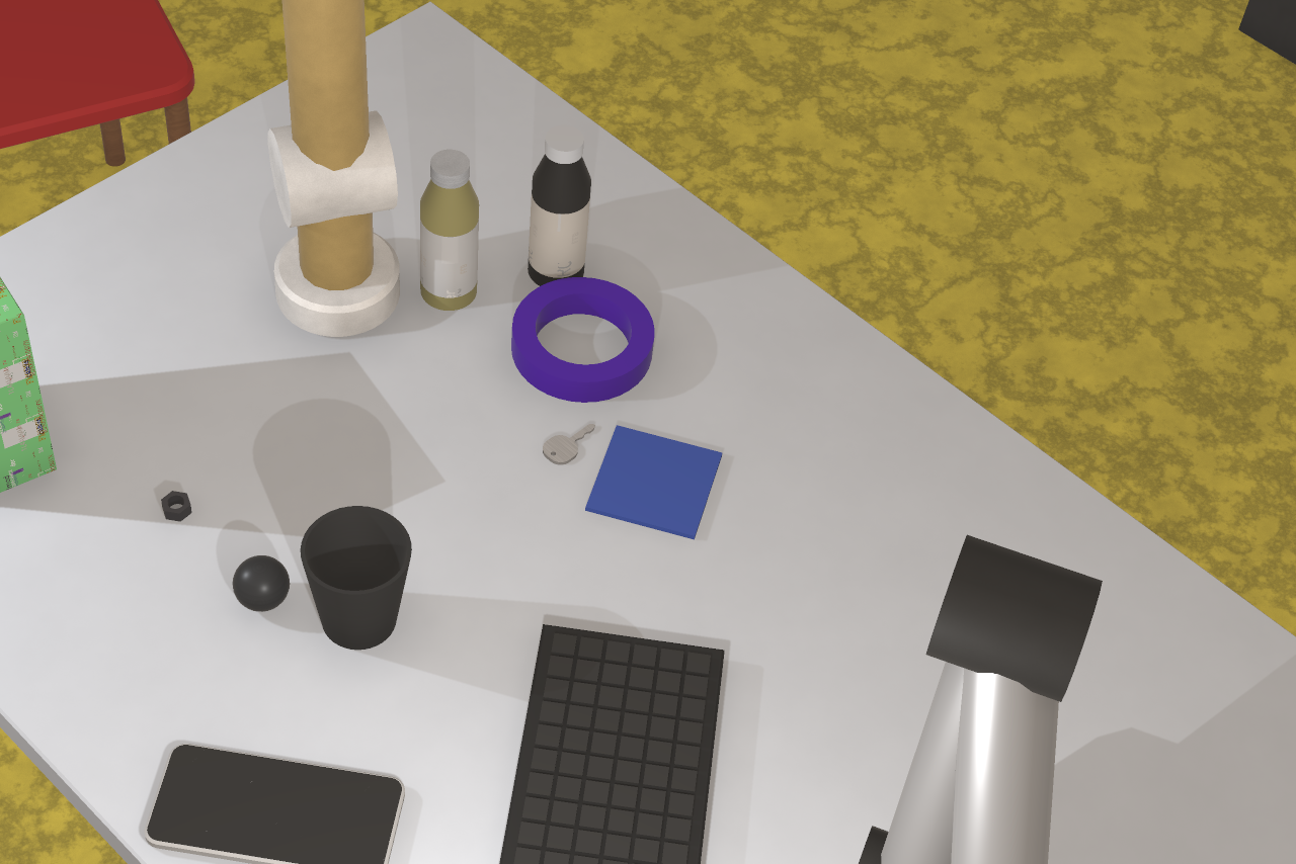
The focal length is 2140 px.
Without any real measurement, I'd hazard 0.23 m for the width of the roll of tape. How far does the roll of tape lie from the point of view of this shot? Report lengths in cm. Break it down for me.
Physical span: about 11.1 cm
Opposite edges: (511, 333), (653, 345)
Span in pixels = sqrt((653 - 511)^2 + (345 - 333)^2) = 143 px
Distance from the camera = focal length * physical span / span in pixels = 2140 * 11.1 / 143 = 166.1 cm
